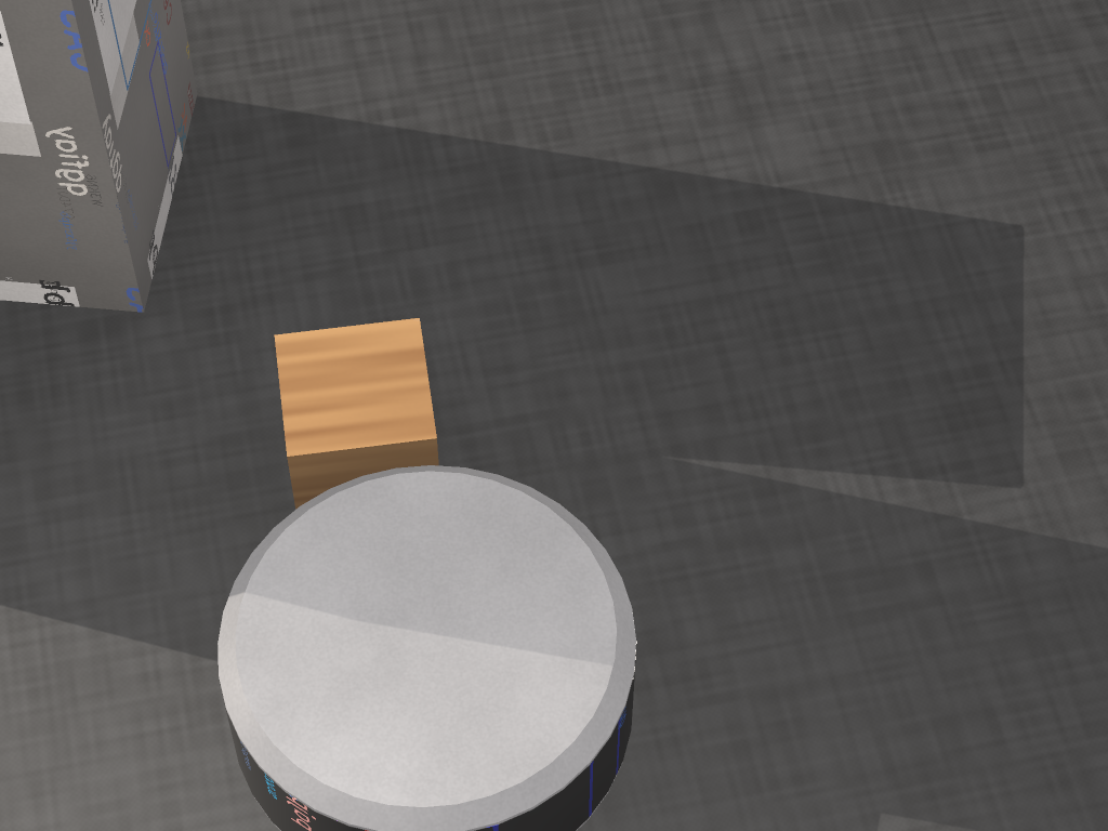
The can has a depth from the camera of 500 mm.
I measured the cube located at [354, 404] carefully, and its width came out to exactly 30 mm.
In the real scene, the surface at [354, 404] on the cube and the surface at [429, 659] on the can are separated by 62 mm, point to point.
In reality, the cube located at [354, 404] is 30 mm wide.
